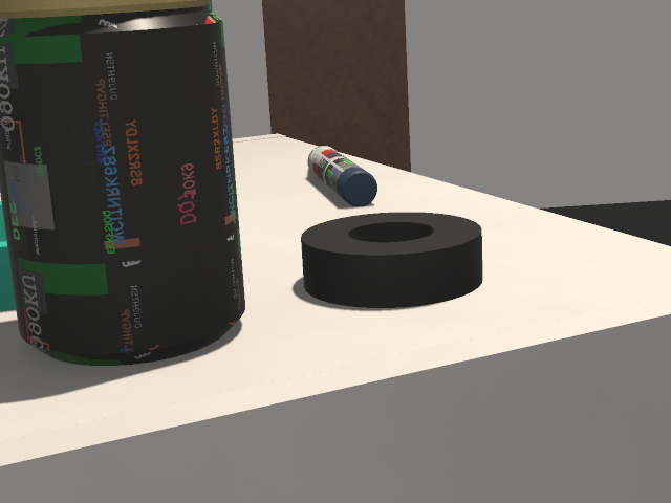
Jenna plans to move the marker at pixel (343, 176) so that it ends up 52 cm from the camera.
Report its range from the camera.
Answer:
53 cm.
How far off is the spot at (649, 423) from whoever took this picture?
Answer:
35 cm.
